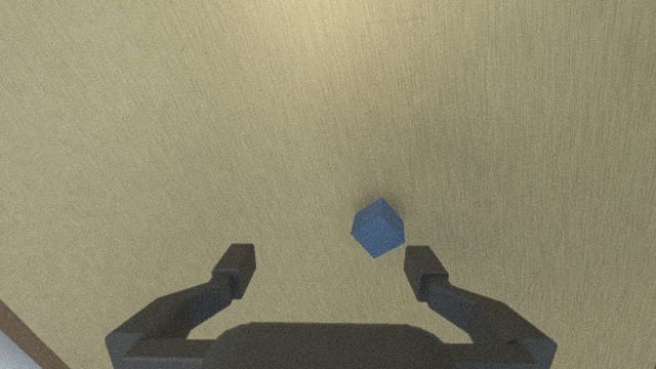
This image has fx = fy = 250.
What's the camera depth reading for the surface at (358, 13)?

The surface at (358, 13) is at a depth of 160 millimeters.

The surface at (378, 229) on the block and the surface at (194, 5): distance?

The direct distance between the surface at (378, 229) on the block and the surface at (194, 5) works out to 211 millimeters.

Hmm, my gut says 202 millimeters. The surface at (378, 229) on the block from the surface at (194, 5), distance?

A string stretched from the surface at (378, 229) on the block to the surface at (194, 5) would measure 211 millimeters.

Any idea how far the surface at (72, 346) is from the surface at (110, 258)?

Going straight from the surface at (72, 346) to the surface at (110, 258) covers 353 millimeters.

